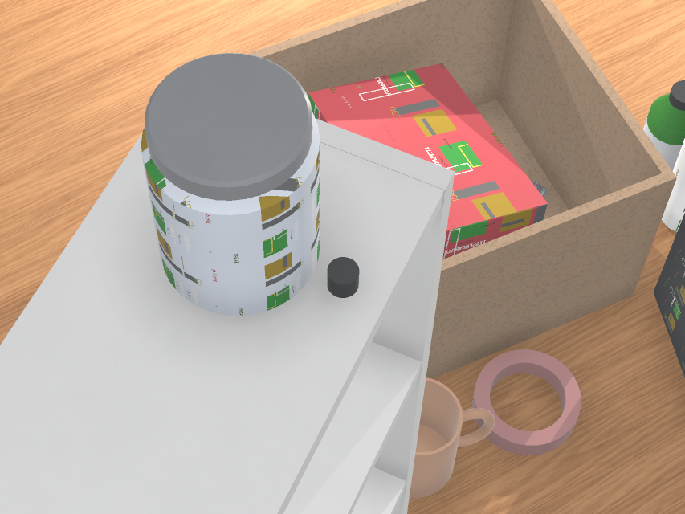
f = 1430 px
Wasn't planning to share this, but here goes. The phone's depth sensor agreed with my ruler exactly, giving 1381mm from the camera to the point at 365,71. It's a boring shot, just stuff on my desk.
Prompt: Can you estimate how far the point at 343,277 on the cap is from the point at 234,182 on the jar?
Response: approximately 111mm

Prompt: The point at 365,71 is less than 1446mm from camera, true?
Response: yes

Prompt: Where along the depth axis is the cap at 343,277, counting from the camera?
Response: approximately 699mm

